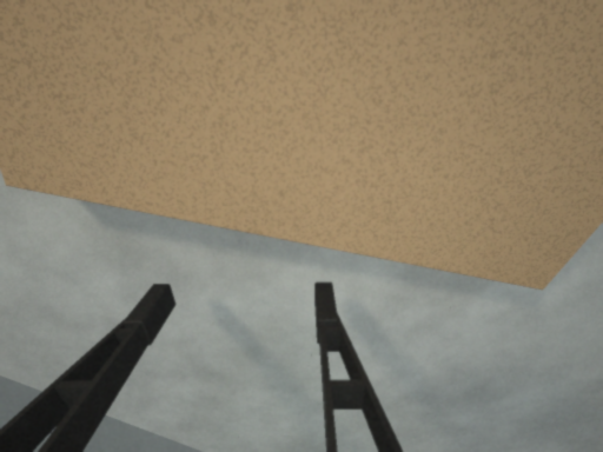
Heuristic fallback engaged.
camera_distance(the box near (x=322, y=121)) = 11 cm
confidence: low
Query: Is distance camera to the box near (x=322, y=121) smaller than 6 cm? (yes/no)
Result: no
